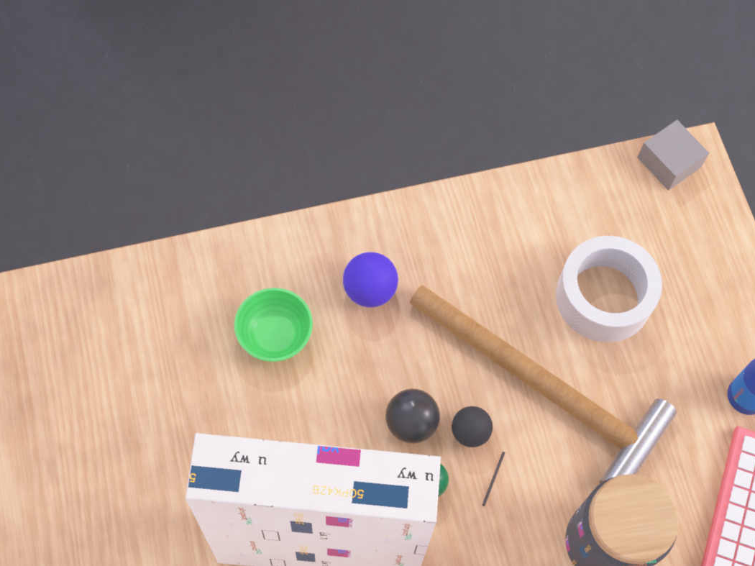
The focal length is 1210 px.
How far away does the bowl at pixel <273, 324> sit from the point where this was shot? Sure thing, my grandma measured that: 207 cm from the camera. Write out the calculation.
Depth ≈ 207.0 cm (given)
There's nothing to calculate: the depth is 207.0 cm.
